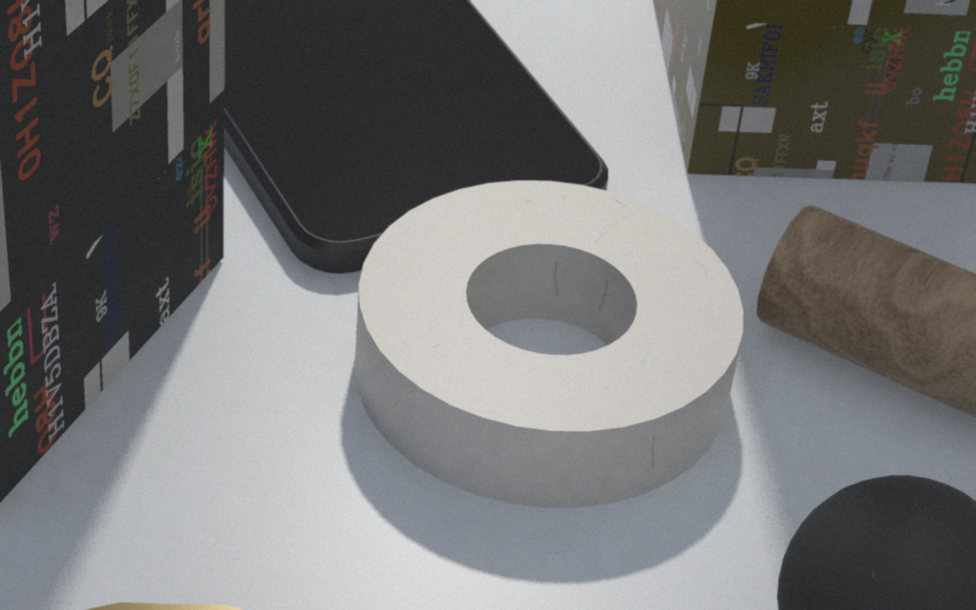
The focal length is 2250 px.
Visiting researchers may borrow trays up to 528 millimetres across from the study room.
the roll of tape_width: 69 millimetres.
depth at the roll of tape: 396 millimetres.
